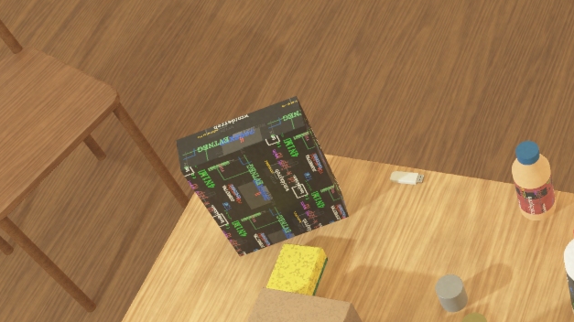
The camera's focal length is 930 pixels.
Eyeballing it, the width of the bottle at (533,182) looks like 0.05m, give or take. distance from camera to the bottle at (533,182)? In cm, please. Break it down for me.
Actual span ~ 4.9 cm
Endpoints: (514, 183), (551, 177)
Apparent span = sqrt((551 - 514)**2 + (183 - 177)**2) = 37 px
Distance from the camera = focal length * actual span / apparent span = 930 * 4.9 / 37 = 123.2 cm
